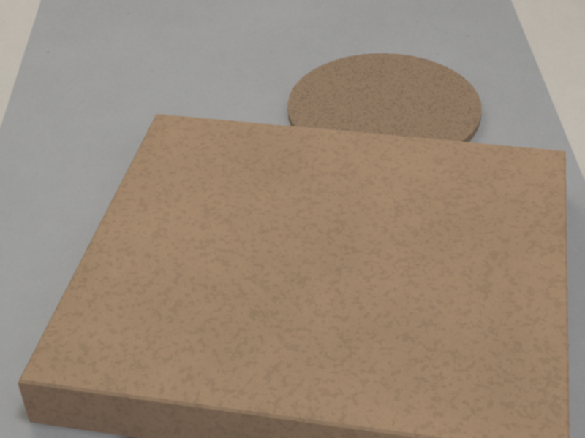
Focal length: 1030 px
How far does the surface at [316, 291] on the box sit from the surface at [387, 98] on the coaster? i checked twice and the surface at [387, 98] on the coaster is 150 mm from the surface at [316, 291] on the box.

150 mm

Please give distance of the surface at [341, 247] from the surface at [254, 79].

153 mm

